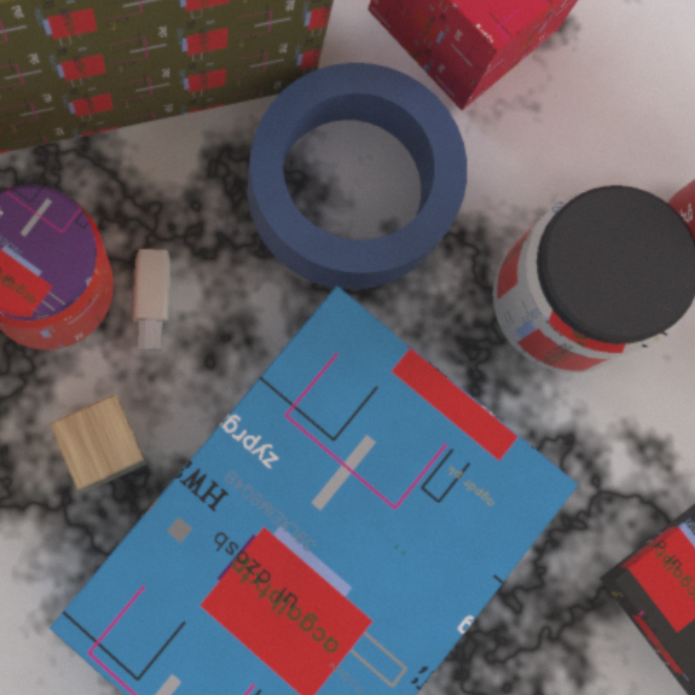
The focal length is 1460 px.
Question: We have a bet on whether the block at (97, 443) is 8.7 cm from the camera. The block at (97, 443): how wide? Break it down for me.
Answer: Distance ≈ 70.8 cm
Edge pixels: (65, 458), (131, 429)
Apparent size = √((131 − 65)² + (458 − 429)²) = 72 px
Real size = distance × apparent size ÷ focal length = 70.8 × 72 ÷ 1460 = 3.5 cm
